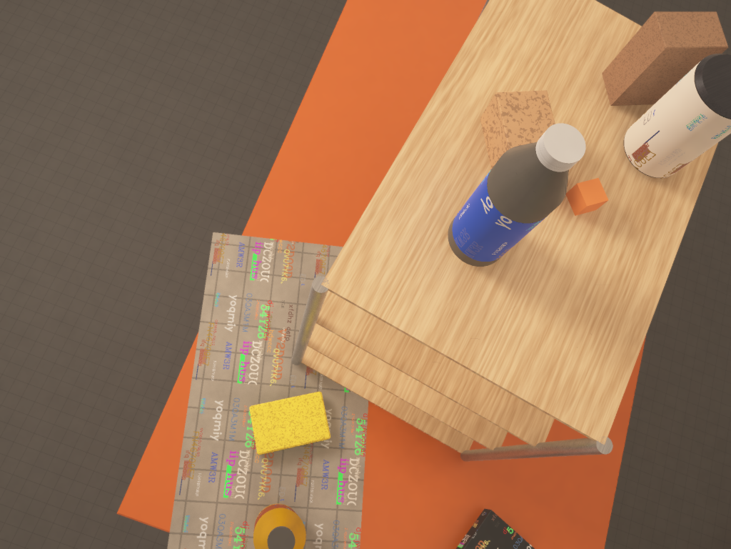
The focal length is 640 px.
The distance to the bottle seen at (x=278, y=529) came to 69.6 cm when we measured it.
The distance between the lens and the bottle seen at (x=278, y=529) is 69.6 cm.
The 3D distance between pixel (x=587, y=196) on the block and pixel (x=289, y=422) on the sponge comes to 51.3 cm.
